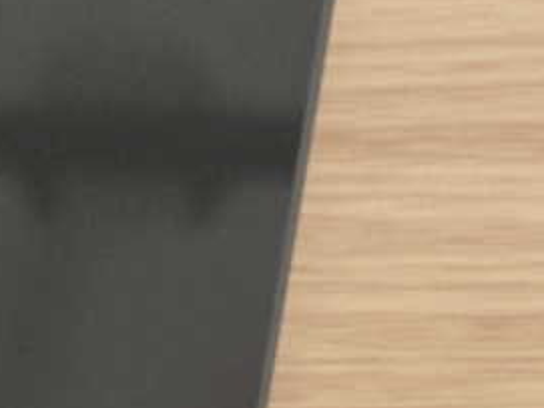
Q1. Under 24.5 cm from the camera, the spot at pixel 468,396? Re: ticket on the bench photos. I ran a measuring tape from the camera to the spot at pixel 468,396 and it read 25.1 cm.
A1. no

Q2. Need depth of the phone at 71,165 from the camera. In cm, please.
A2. approximately 21.5 cm

